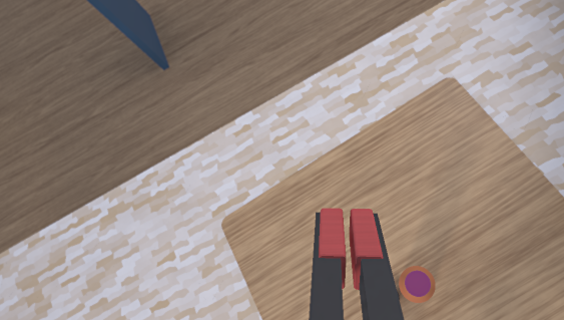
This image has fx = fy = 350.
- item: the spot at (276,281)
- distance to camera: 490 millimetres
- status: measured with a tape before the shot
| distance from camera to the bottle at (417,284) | 342 millimetres |
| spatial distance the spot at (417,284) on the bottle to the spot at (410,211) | 137 millimetres |
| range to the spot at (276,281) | 490 millimetres |
